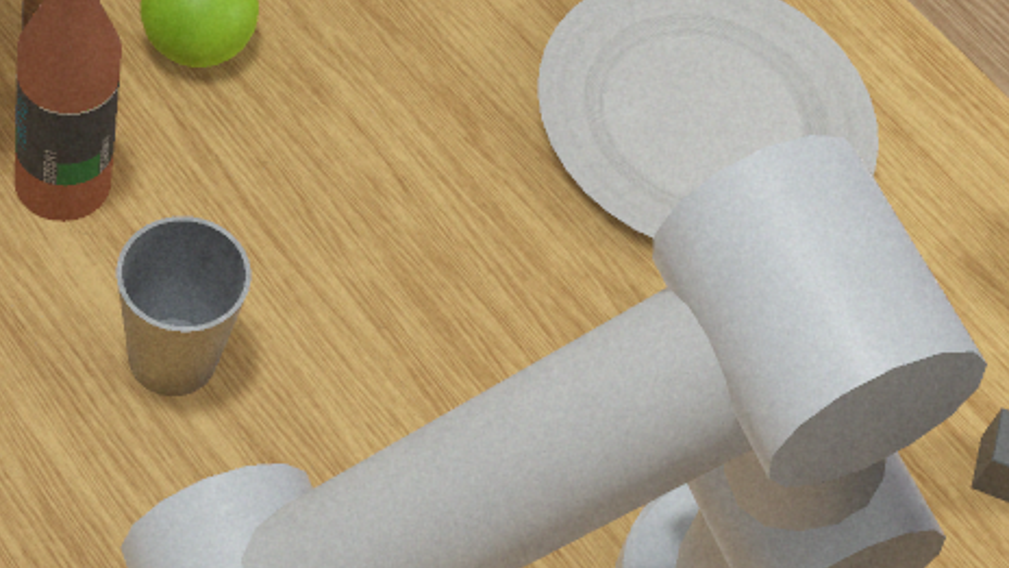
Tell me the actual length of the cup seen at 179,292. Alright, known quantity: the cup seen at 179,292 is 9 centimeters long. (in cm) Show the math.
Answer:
Actual size = 9.0 cm (as stated)
Answer: 9.0 cm
